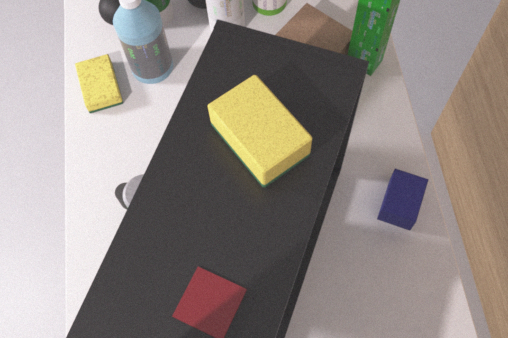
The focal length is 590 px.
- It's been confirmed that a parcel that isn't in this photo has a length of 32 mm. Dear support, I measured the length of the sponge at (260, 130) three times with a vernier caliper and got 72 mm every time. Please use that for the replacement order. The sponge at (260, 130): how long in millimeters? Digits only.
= 72
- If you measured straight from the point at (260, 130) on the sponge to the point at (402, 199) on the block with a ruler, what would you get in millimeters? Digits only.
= 256
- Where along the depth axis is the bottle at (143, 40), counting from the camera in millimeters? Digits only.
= 637
